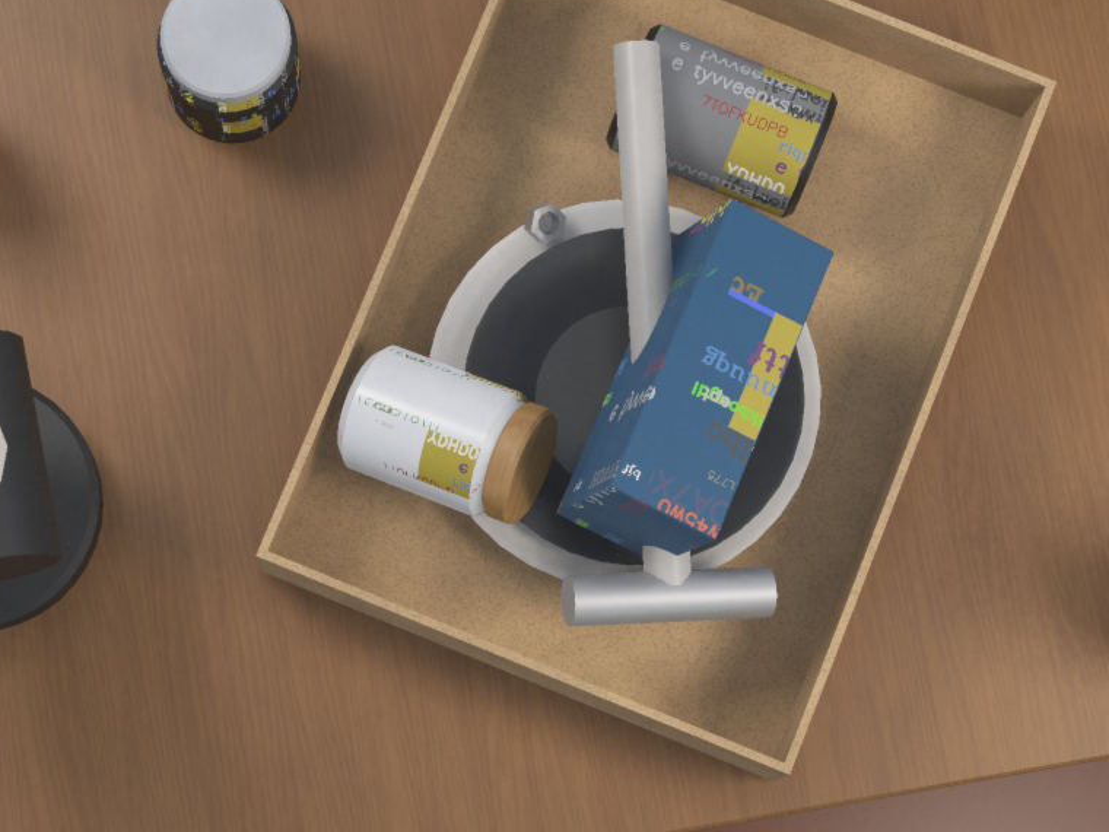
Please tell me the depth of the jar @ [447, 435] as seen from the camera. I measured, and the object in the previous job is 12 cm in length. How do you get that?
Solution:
Physical size: about 11.4 cm
Opposite edges: (348, 396), (547, 473)
Apparent size = sqrt((547 - 348)^2 + (473 - 396)^2) = 213 px
Focal length: about 3370 px
Distance from the camera = focal length * physical size / apparent size = 3370 * 11.4 / 213 = 180.4 cm
